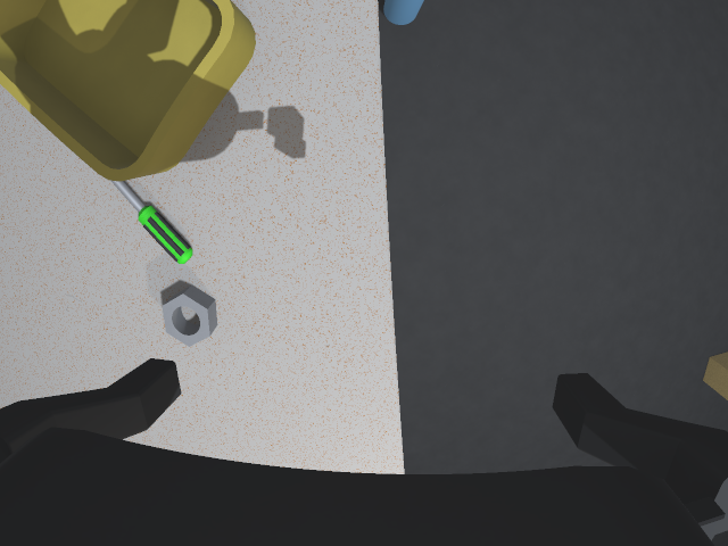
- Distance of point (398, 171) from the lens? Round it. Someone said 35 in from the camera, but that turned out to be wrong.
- The camera is 42 in from point (398, 171).
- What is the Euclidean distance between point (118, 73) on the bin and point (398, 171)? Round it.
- 34 in
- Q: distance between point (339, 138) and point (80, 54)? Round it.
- They're about 9 in apart.
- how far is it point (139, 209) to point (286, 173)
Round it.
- I'd say 5 in.
